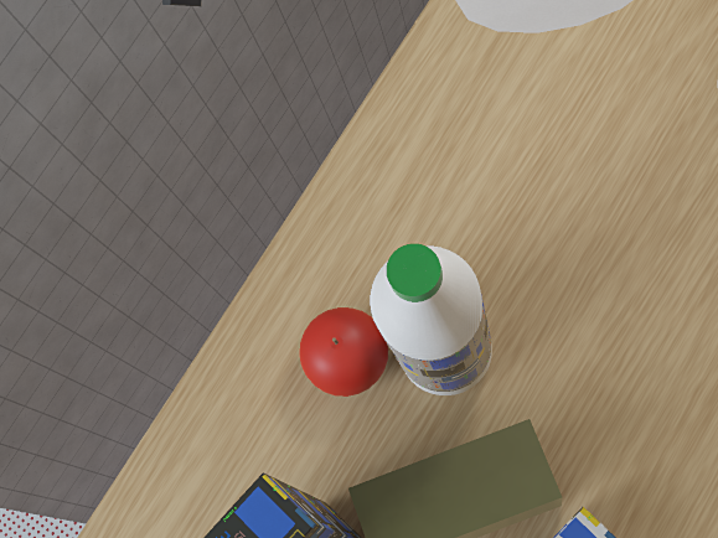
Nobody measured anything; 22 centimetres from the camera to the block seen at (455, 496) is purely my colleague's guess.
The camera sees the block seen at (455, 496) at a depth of 72.7 centimetres.
